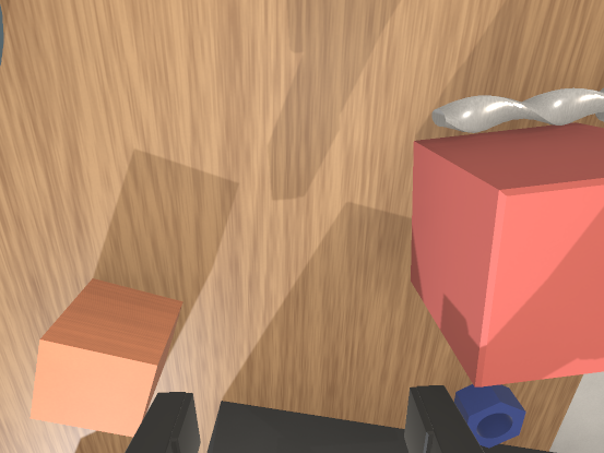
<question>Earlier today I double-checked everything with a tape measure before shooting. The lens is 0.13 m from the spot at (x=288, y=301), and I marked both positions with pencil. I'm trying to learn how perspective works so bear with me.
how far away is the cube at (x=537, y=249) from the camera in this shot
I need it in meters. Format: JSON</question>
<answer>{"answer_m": 0.071}</answer>
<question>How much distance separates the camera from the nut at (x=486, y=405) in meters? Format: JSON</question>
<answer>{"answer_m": 0.141}</answer>
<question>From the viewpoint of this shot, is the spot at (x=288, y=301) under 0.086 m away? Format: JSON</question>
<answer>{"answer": false}</answer>
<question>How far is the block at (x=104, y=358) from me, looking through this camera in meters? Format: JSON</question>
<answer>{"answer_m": 0.098}</answer>
